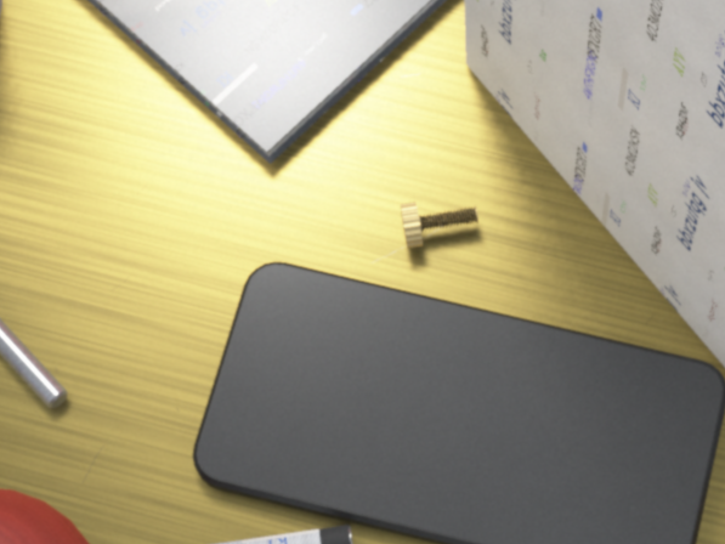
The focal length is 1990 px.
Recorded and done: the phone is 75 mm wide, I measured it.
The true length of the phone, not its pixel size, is 156 mm.
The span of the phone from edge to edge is 75 mm.
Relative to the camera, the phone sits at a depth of 613 mm.
